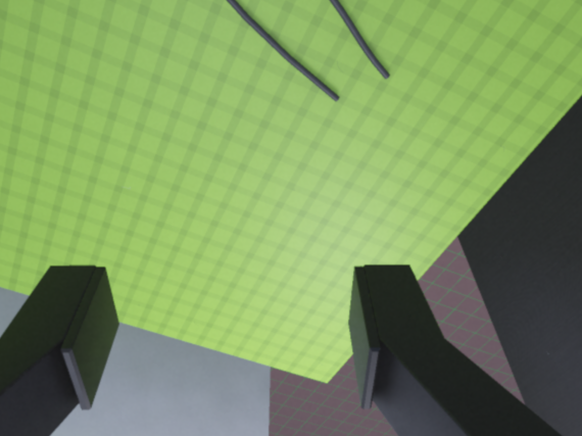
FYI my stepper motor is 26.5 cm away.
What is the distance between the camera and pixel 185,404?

66.2 cm

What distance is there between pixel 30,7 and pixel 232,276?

25.4 cm

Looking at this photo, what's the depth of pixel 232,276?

45.8 cm

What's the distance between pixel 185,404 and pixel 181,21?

49.8 cm

